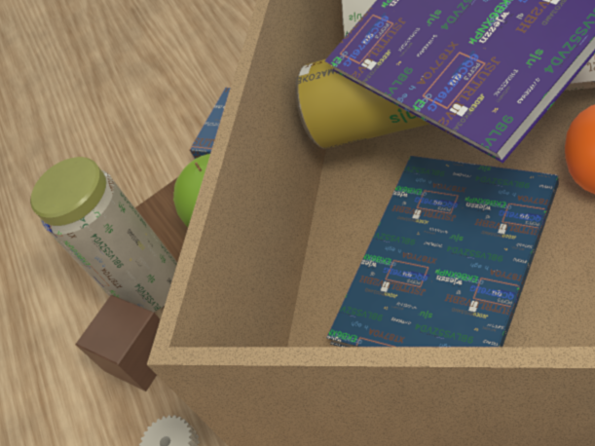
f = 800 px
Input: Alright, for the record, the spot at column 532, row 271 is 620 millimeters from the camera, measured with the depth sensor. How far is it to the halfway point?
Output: 310 millimeters.
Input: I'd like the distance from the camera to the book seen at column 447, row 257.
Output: 639 millimeters.
